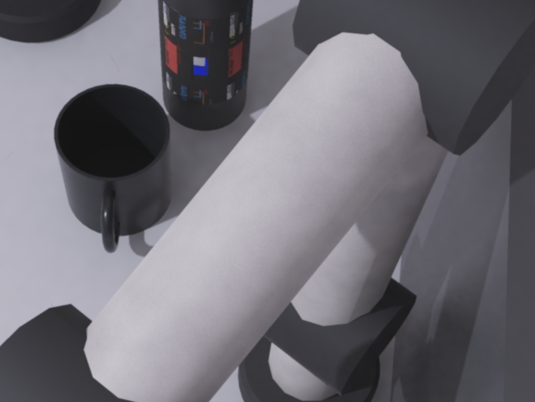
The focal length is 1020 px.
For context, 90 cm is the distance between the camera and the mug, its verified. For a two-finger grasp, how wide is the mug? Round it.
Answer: 9 cm wide.
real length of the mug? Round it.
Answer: 13 cm.
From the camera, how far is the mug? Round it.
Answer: It's 90 cm away.
